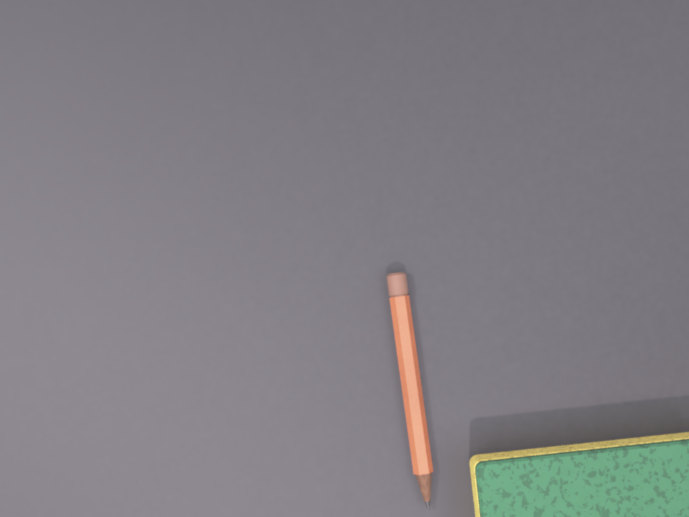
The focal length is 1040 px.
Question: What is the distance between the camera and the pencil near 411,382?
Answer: 428 mm

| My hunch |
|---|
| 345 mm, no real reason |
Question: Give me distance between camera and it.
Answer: 428 mm

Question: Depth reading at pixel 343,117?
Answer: 441 mm

